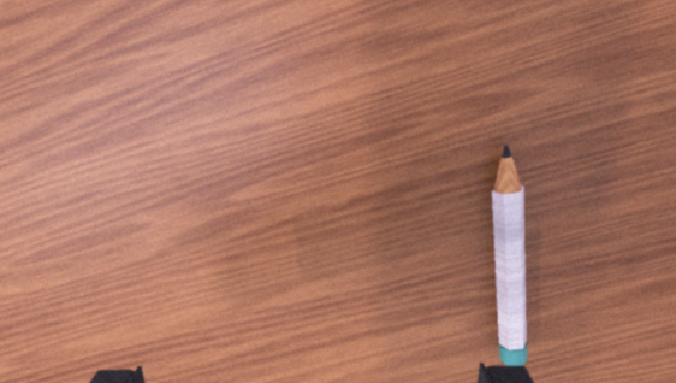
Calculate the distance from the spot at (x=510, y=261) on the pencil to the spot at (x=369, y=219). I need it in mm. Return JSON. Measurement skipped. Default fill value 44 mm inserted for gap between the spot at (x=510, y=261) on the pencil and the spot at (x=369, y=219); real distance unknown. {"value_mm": 51}
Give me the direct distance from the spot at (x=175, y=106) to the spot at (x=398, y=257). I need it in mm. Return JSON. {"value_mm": 94}
